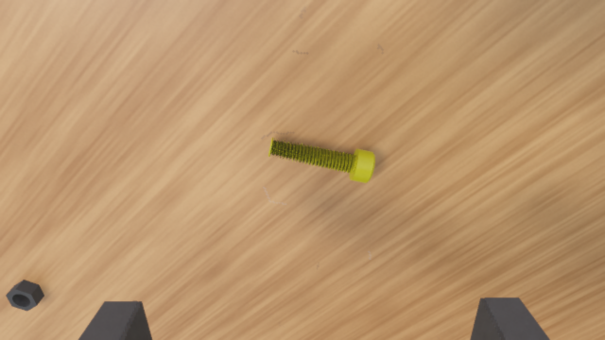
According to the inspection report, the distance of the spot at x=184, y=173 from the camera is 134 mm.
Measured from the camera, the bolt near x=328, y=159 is 123 mm away.
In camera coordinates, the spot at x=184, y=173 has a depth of 134 mm.
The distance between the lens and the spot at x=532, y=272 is 150 mm.
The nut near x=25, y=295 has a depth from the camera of 155 mm.
